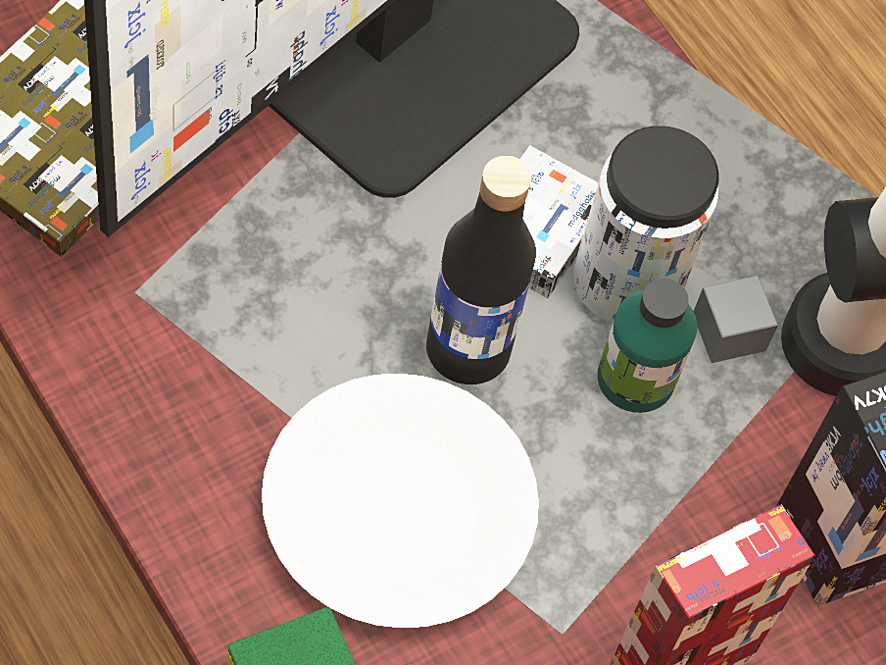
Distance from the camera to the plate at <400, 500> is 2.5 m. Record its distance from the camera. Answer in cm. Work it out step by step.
Depth = 250.0 cm, as given
No estimate is needed, so the answer is 250.0 cm.
